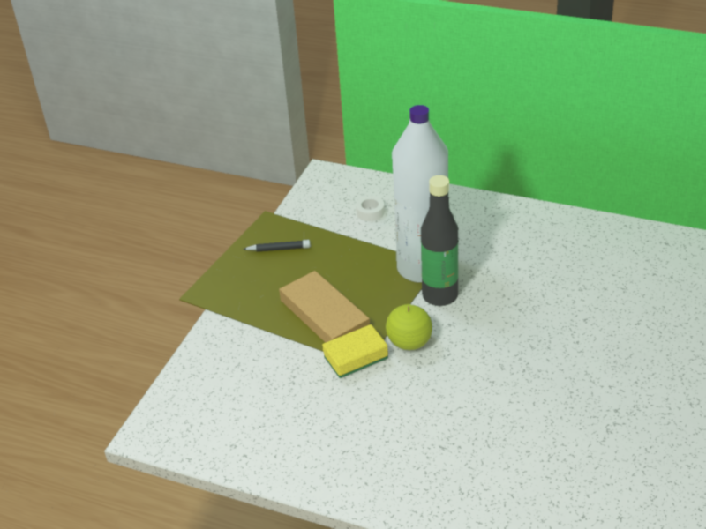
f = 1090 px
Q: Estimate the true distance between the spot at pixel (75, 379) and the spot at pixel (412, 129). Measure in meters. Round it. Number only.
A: 1.3
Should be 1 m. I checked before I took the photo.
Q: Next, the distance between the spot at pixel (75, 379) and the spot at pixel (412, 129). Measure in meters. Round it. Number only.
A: 1
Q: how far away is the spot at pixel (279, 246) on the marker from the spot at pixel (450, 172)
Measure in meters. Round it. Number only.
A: 0.4
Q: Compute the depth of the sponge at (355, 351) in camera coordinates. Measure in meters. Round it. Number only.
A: 1.3
